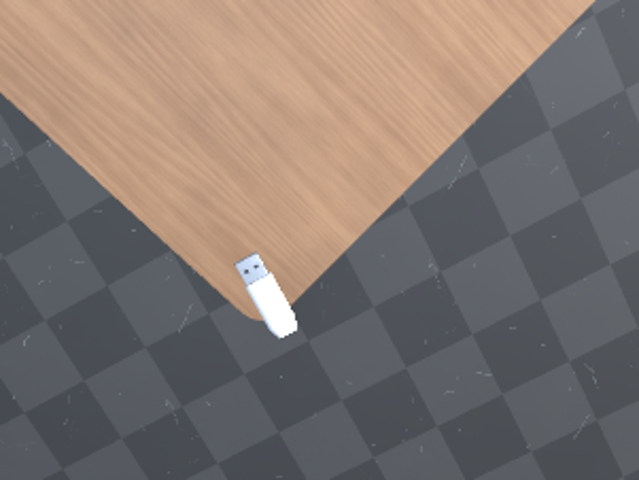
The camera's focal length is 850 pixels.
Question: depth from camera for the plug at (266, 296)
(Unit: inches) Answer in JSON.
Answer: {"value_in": 16.1}

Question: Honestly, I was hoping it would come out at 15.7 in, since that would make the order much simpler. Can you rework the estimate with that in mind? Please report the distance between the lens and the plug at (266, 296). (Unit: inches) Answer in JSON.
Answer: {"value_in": 16.1}

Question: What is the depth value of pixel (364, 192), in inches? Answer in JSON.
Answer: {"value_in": 16.2}

